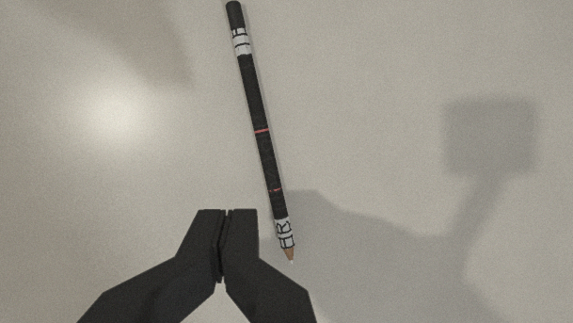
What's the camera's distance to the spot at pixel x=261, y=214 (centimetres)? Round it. approximately 21 cm
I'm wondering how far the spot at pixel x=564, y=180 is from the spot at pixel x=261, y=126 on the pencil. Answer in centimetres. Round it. approximately 17 cm
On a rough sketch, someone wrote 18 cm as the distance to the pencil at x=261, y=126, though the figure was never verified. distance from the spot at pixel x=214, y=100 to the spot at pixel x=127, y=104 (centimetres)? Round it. approximately 5 cm
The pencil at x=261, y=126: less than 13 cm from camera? no
